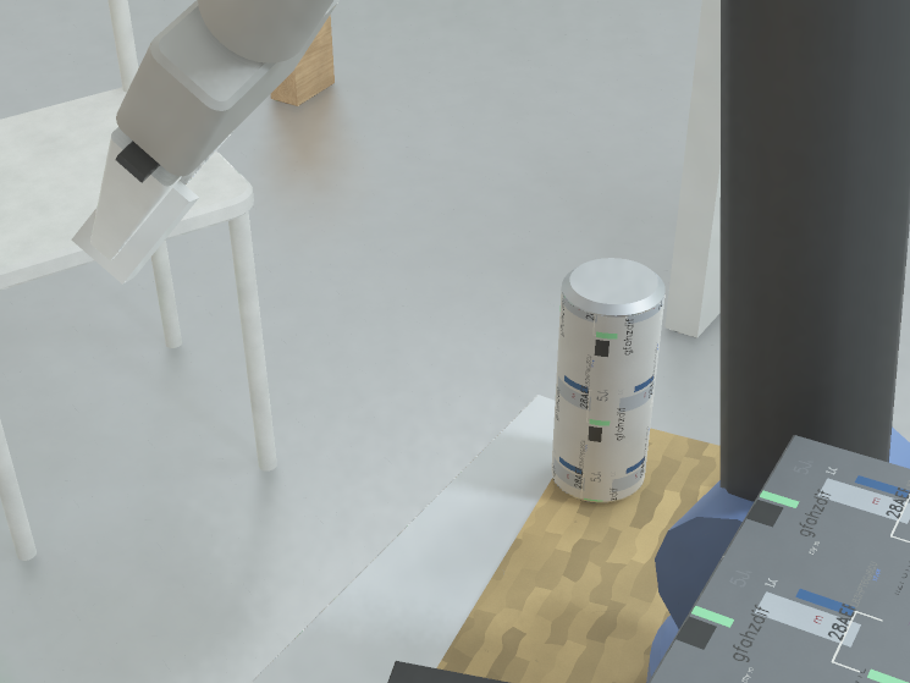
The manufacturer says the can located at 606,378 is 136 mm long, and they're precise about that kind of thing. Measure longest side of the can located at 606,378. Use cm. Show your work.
Actual size ≈ 13.6 cm (as stated)
So the length is 13.6 cm.
